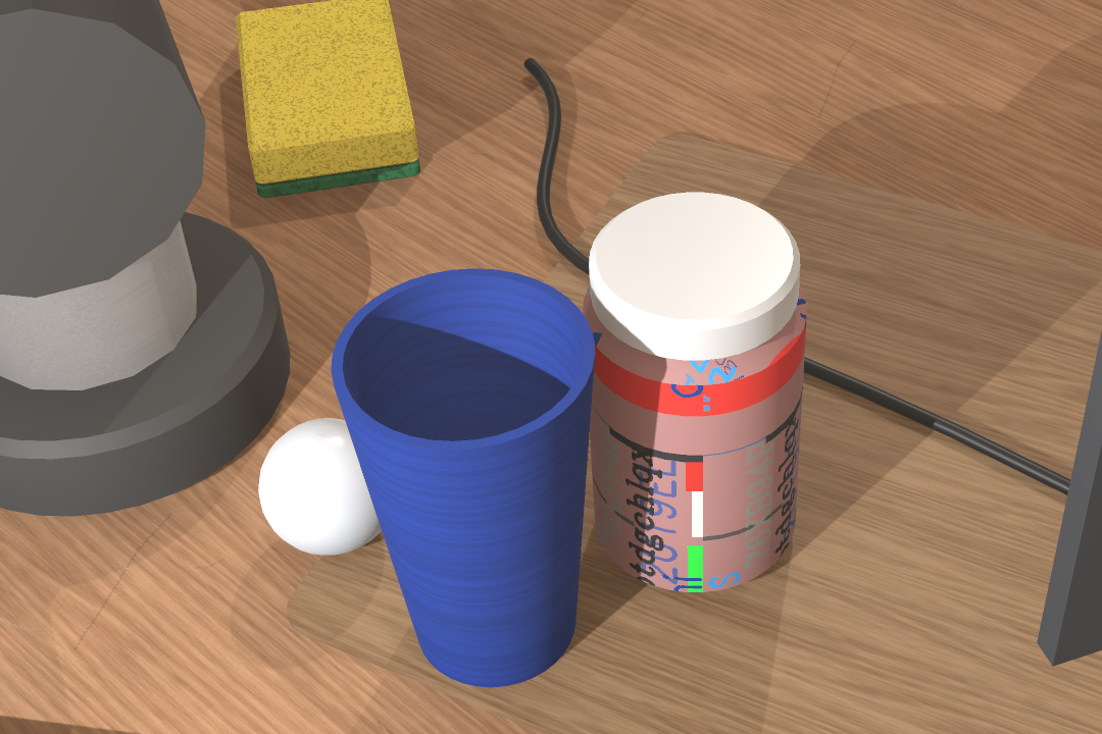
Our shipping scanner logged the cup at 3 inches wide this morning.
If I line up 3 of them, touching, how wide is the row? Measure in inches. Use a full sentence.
That comes to 9 inches.
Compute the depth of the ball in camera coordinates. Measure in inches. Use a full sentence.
The camera is separated from the ball by 27.2 inches.
